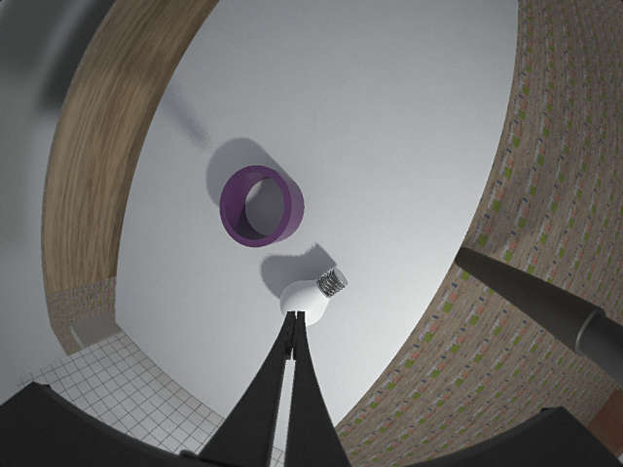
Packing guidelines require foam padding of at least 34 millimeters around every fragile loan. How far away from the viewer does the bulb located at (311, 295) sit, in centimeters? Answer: 25.8 cm
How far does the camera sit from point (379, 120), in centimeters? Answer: 26.6 cm
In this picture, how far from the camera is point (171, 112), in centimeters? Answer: 34.6 cm
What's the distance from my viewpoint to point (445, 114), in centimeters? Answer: 24.3 cm
